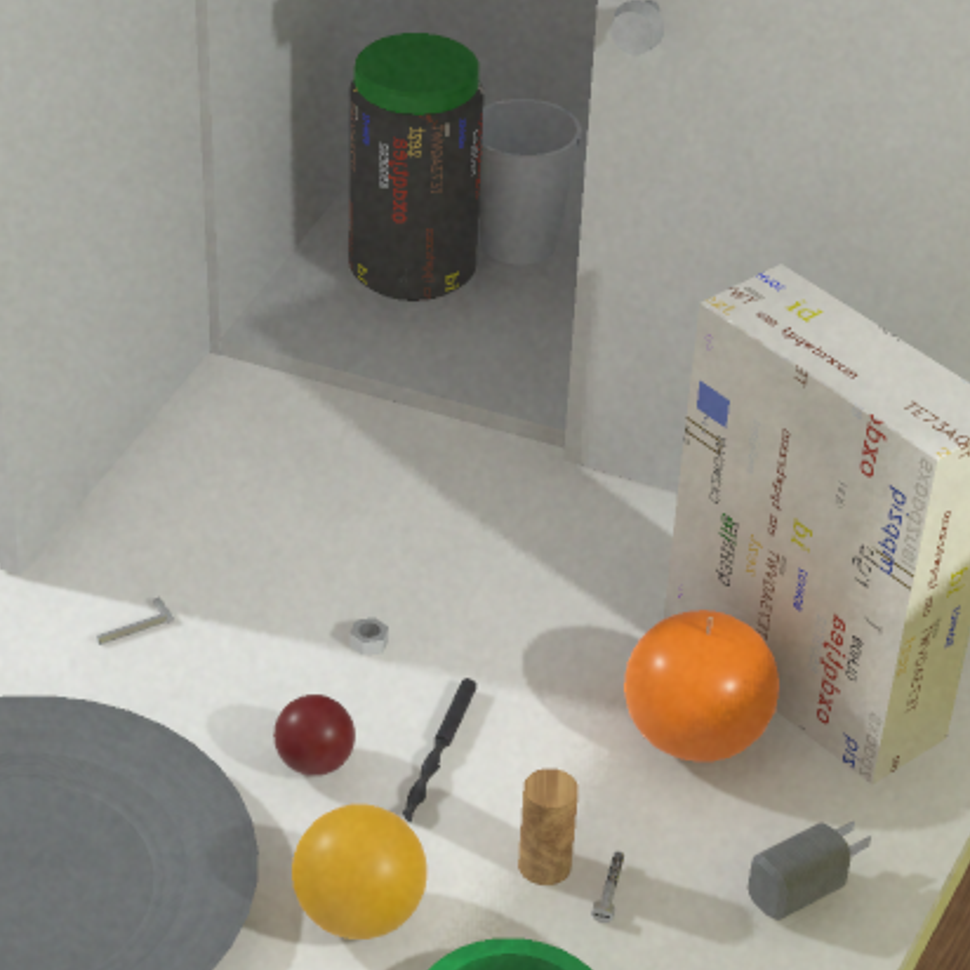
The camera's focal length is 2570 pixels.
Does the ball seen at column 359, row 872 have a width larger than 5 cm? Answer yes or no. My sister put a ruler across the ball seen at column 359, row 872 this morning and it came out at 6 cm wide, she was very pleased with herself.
Yes
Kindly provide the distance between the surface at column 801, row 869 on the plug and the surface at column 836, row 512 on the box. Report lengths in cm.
It comes to 17 cm.
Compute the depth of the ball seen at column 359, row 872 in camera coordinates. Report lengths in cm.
114 cm.
